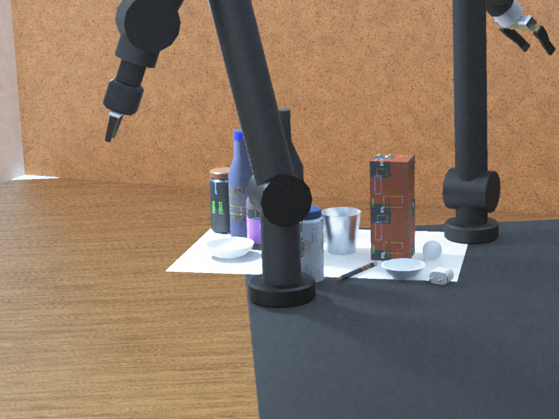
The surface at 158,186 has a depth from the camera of 680 cm.
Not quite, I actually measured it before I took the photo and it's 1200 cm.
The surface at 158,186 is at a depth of 1200 cm.
